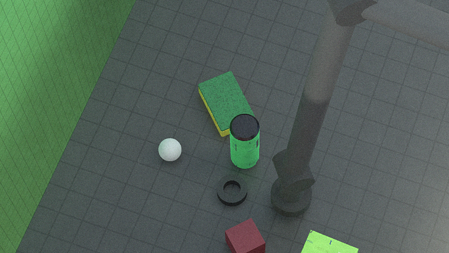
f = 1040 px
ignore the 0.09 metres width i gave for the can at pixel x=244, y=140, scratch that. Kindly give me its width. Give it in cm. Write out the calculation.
Distance ≈ 185.0 cm
Edge pixels: (230, 141), (259, 141)
Size in pixels = 259 − 230 = 29 px
Actual size = distance × size in pixels / focal length = 185.0 × 29 / 1040 = 5.2 cm
